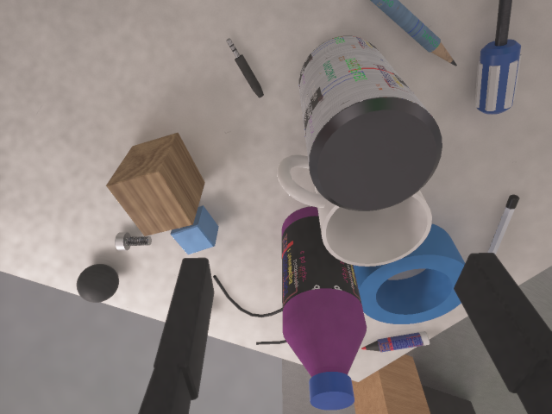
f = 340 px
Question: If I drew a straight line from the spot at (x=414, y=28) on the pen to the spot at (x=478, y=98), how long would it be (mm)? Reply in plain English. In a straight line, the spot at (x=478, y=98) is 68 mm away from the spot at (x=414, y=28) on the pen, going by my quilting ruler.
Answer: In the real scene, the spot at (x=414, y=28) on the pen and the spot at (x=478, y=98) are separated by 68 mm, point to point.

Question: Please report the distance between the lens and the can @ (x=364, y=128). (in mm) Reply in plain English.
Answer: Seen from the camera, the can @ (x=364, y=128) lies at a depth of 142 mm.

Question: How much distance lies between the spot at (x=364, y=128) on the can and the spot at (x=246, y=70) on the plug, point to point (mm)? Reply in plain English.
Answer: A string stretched from the spot at (x=364, y=128) on the can to the spot at (x=246, y=70) on the plug would measure 118 mm.

